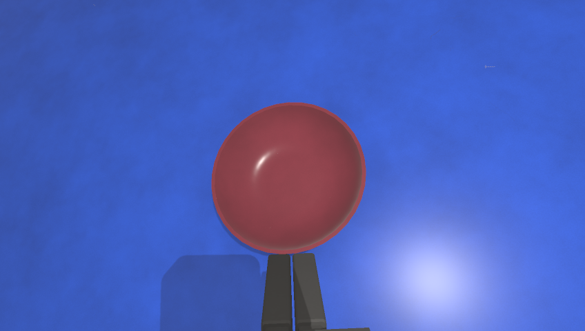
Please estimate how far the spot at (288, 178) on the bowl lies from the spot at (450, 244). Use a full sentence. A string stretched from the spot at (288, 178) on the bowl to the spot at (450, 244) would measure 14.5 cm.
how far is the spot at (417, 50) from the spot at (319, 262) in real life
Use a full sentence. A straight line from the spot at (319, 262) to the spot at (417, 50) would be 22.1 cm long.
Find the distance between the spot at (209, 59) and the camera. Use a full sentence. The depth of the spot at (209, 59) is 39.4 cm.
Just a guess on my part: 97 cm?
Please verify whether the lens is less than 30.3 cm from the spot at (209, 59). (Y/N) N.
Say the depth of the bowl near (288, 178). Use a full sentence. Relative to the camera, the bowl near (288, 178) sits at a depth of 32.7 cm.
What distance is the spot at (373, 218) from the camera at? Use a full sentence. Along the camera's viewing axis, the spot at (373, 218) is 30.3 cm out.
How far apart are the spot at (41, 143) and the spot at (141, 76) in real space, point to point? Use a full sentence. The distance from the spot at (41, 143) to the spot at (141, 76) is 13.8 cm.
